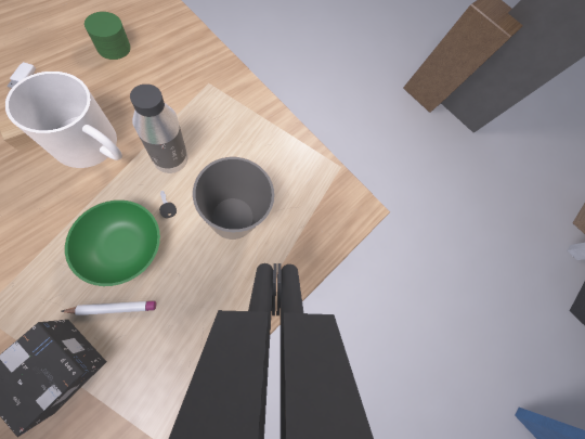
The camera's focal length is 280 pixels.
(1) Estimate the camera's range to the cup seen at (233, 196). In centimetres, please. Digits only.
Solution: 37.2
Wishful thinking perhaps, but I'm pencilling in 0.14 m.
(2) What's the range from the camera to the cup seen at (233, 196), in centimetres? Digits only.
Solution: 37.2
